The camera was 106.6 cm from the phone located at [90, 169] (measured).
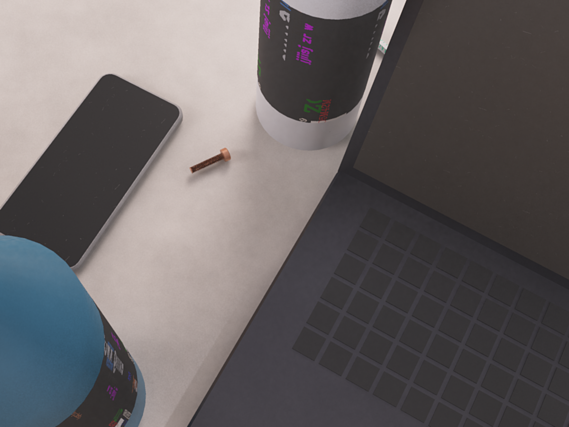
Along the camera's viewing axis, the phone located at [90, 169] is 106.6 cm out.
